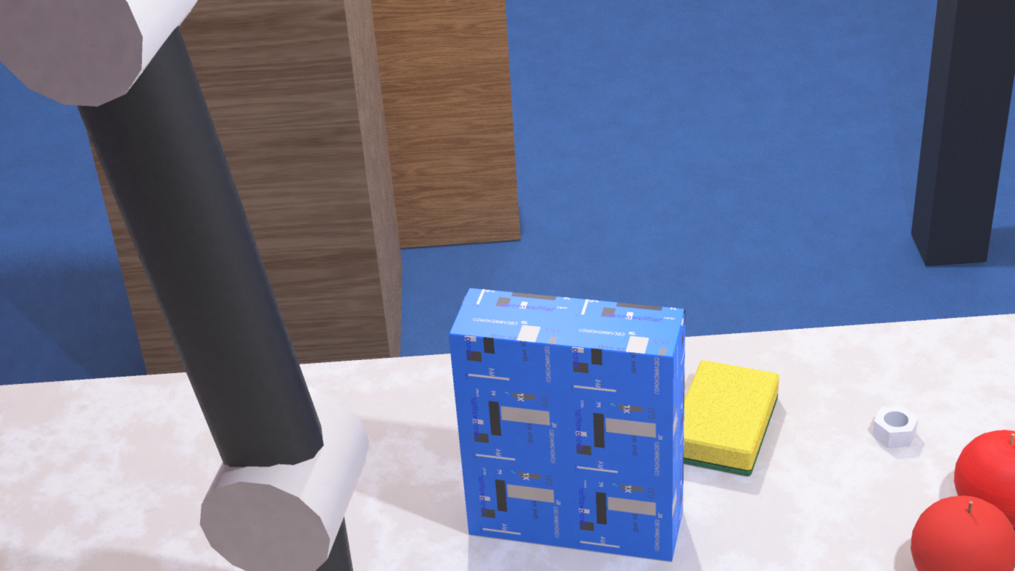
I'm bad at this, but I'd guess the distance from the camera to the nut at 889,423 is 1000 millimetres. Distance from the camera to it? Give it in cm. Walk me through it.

True size ≈ 3.5 cm
Opposite edges: (873, 424), (916, 429)
Size in pixels = sqrt((916 - 873)^2 + (429 - 424)^2) = 43 px
Focal length ≈ 1560 px
Distance from the camera = focal length * true size / size in pixels = 1560 * 3.5 / 43 = 127.0 cm
